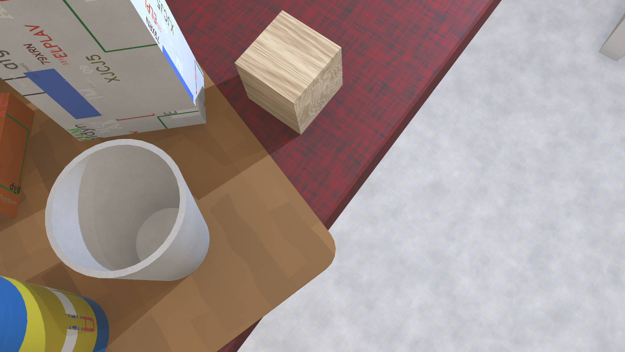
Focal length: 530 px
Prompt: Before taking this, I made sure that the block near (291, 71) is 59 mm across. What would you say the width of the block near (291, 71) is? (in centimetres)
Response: 5.9 cm

